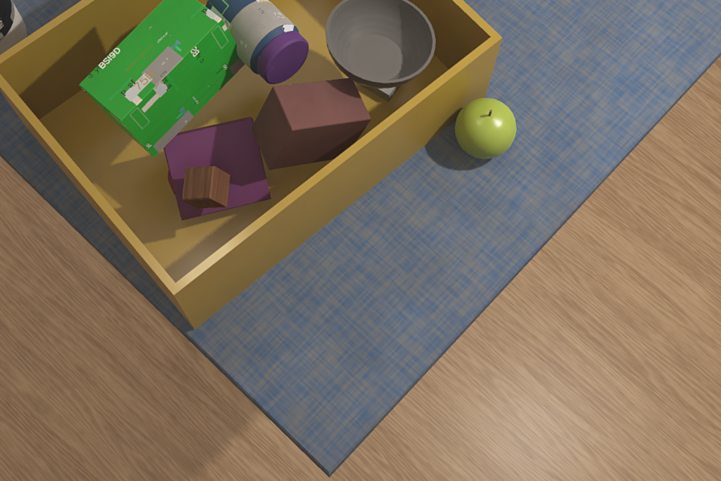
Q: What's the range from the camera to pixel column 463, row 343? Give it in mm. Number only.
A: 1877
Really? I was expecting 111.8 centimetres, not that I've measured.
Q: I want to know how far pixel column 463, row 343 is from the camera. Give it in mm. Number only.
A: 1877
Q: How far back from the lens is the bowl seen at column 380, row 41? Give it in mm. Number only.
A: 949
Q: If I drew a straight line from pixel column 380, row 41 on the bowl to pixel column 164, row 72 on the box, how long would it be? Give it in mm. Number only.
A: 229
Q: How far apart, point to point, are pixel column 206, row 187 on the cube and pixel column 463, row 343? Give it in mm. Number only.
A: 1085
